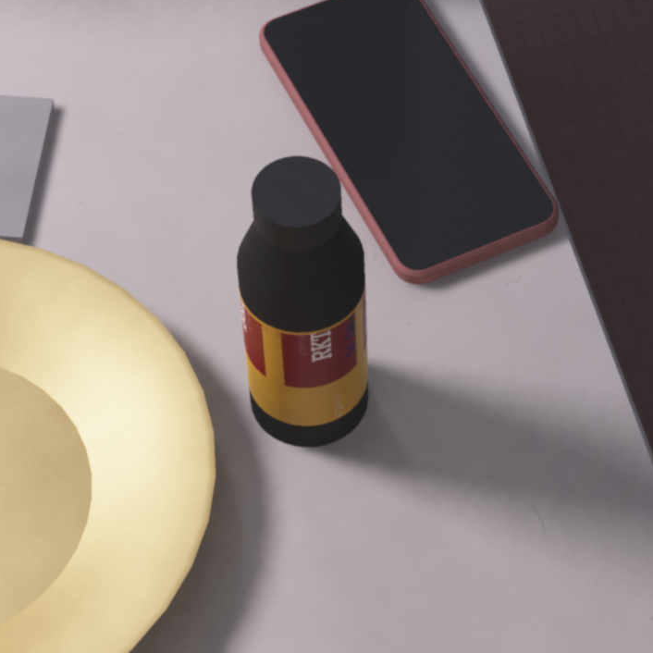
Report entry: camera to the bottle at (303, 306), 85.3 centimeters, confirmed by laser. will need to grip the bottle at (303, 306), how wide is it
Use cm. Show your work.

Distance from the camera = 85.3 cm (your figure)
Edges: (240, 304), (365, 298)
Apparent size = sqrt((365 - 240)^2 + (304 - 298)^2) = 125 px
Focal length ≈ 2460 px
Actual size = distance from the camera * apparent size / focal length = 85.3 * 125 / 2460 = 4.3 cm
